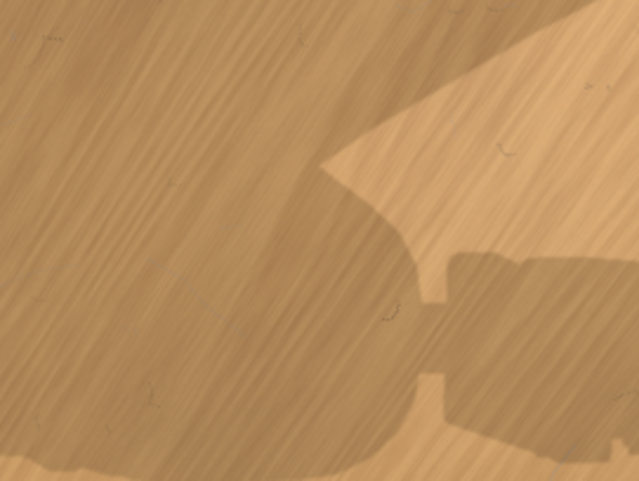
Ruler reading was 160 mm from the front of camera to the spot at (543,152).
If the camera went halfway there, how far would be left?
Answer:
80 mm
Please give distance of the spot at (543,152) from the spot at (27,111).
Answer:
79 mm
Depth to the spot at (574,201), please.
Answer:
163 mm
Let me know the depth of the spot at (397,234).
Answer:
165 mm
